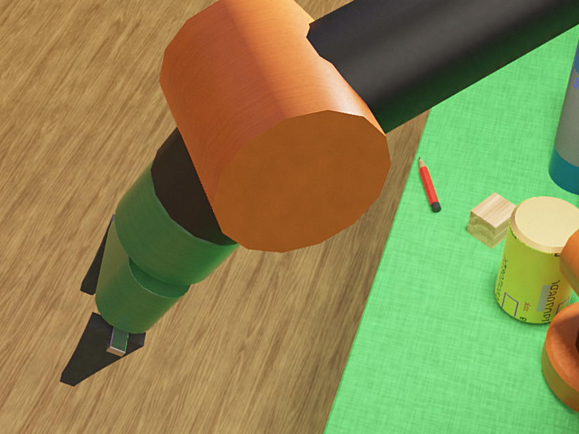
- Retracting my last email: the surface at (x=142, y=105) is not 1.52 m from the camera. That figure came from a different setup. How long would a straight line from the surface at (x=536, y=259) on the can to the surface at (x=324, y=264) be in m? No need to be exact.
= 1.1
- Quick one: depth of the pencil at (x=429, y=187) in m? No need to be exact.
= 1.25
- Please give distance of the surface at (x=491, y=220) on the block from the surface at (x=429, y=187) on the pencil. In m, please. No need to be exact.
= 0.09
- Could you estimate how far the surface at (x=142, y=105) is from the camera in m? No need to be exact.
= 2.47
